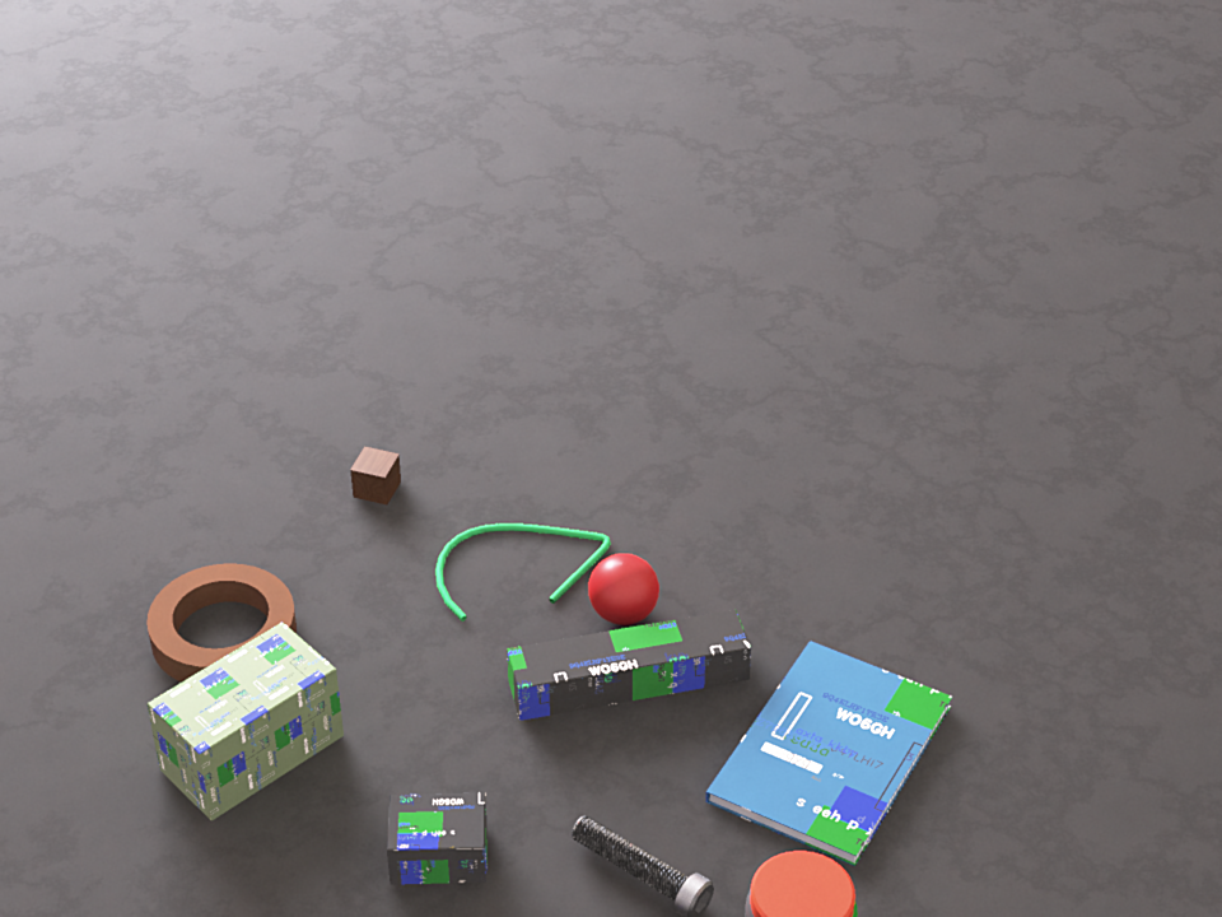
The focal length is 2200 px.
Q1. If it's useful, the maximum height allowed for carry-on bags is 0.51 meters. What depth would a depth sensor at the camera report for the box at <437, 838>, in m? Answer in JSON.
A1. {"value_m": 1.55}

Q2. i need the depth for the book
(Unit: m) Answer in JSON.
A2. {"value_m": 1.65}

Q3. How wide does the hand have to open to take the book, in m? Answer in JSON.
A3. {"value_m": 0.12}

